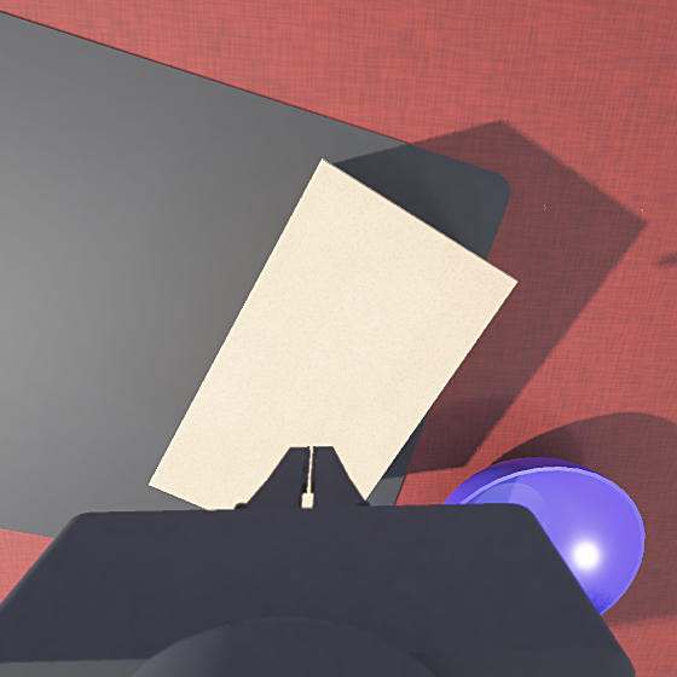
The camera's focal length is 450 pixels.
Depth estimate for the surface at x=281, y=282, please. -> 24 centimeters
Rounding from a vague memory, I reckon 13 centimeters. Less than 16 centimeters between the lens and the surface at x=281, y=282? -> nope
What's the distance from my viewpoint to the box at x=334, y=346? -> 25 centimeters
